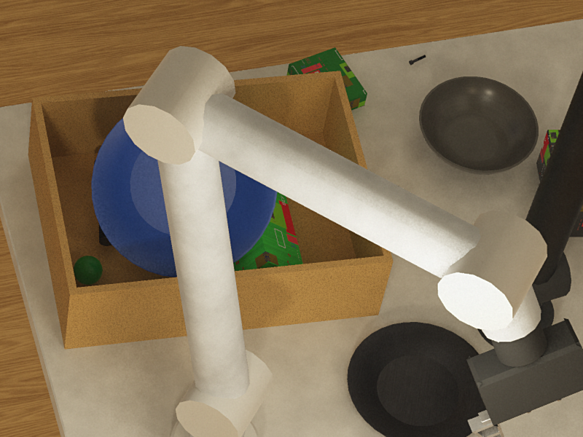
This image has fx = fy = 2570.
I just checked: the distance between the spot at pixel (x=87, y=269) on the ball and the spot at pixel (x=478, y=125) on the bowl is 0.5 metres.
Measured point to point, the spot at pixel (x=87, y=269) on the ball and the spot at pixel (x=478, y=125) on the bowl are 0.5 metres apart.
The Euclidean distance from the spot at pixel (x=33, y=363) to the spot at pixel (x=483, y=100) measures 0.8 metres.
